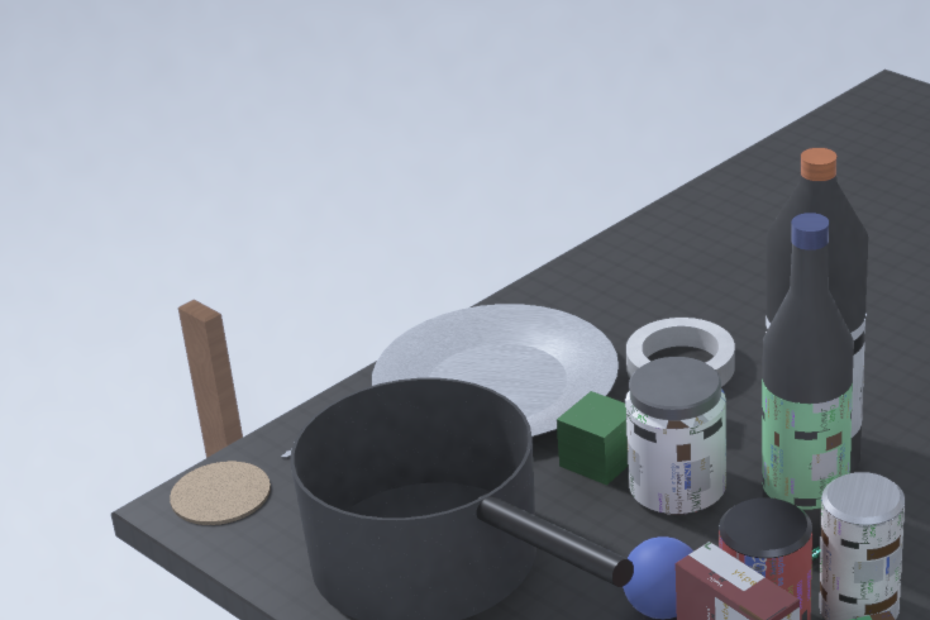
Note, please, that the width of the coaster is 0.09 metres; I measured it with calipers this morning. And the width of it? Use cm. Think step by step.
Actual size = 9.0 cm (from the question)
No estimate is needed, so the answer is 9.0 cm.
